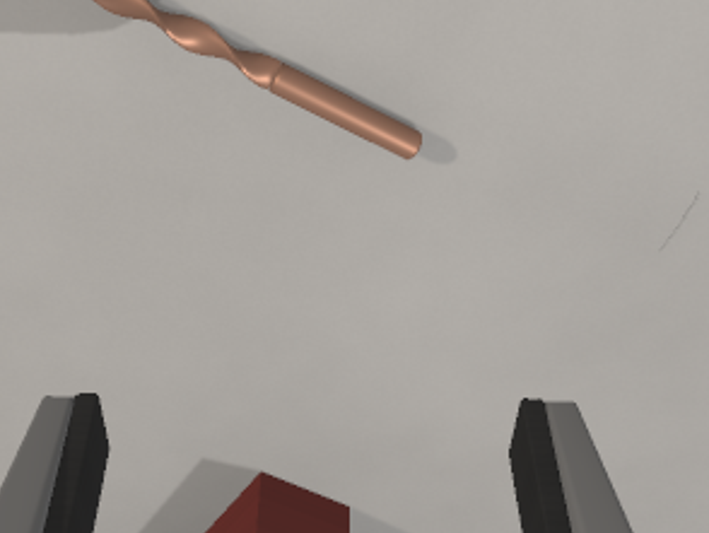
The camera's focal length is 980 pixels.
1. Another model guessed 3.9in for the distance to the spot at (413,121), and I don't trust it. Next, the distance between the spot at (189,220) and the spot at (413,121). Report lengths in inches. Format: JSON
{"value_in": 1.9}
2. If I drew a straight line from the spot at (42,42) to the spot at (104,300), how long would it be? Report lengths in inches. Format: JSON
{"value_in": 2.3}
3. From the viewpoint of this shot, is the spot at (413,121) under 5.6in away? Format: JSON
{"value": false}
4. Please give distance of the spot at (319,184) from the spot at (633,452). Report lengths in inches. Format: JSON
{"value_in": 4.1}
